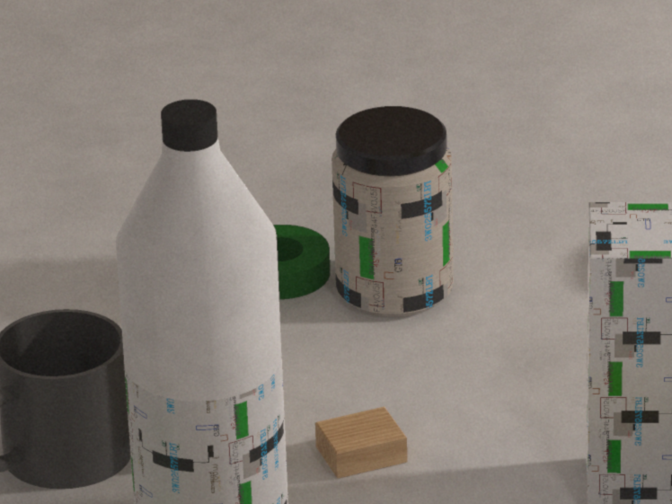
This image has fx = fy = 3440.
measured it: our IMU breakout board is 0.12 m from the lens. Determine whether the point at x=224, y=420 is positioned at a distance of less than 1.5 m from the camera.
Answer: no
